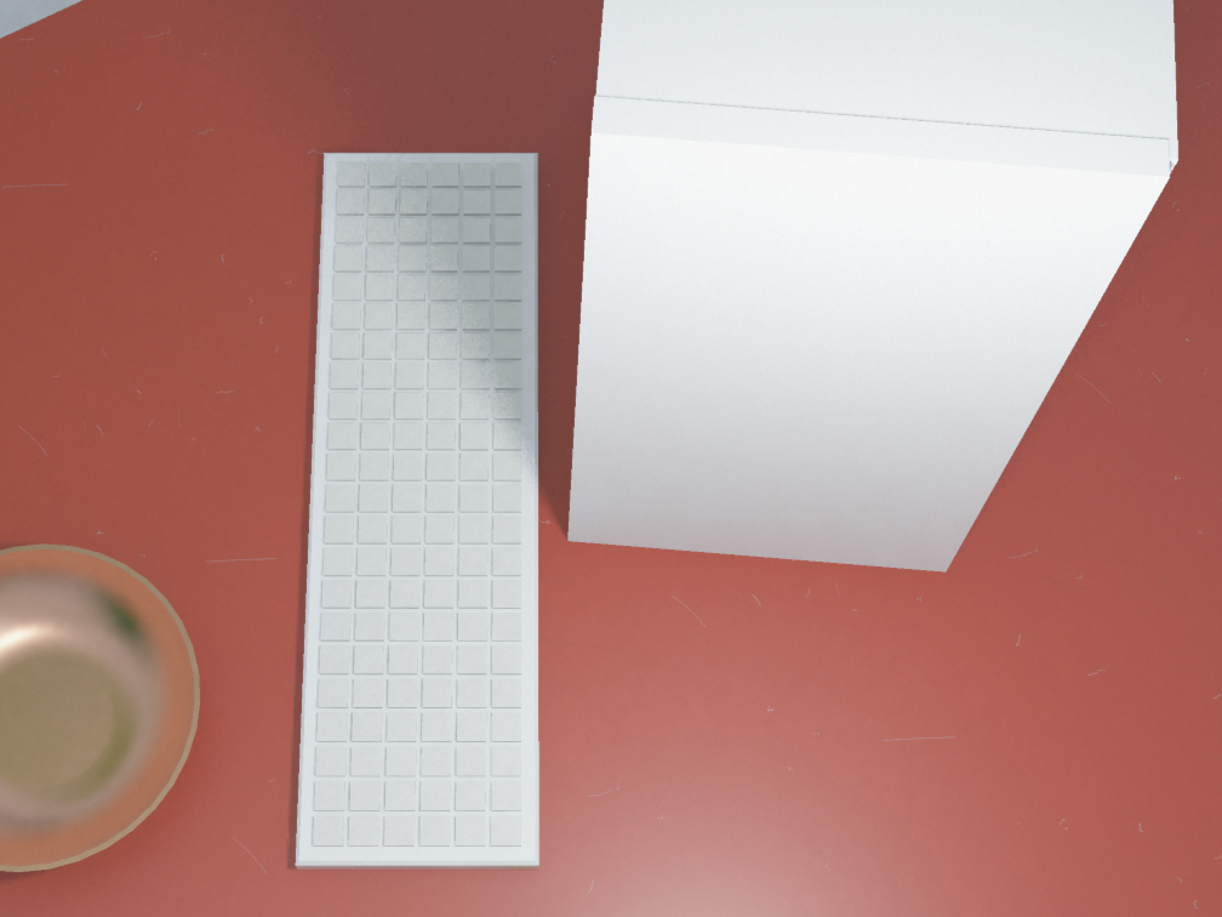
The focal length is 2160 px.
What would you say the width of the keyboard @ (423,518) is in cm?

13 cm.

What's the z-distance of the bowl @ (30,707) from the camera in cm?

120 cm.

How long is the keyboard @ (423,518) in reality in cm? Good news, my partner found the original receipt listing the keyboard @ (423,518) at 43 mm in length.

43 mm can't be right. It looks like about 43 cm.

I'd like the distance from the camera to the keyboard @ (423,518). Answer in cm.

123 cm.

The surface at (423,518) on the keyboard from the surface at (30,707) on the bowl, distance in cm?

24 cm.

